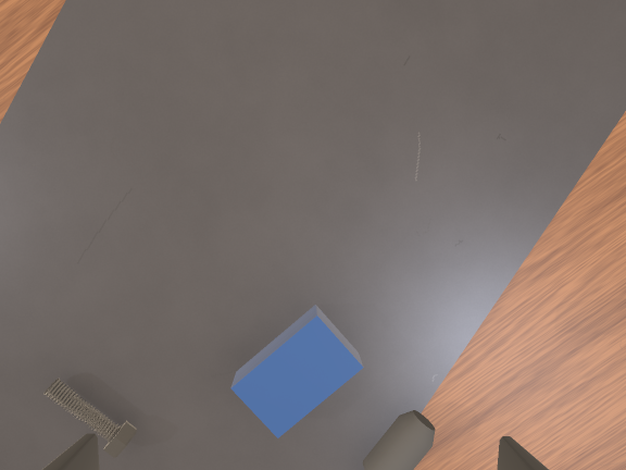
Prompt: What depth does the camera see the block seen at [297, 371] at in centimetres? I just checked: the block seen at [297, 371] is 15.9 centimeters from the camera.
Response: 15.9 centimeters.

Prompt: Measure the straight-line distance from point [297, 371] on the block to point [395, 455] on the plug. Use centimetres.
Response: Approximately 4.7 centimeters.

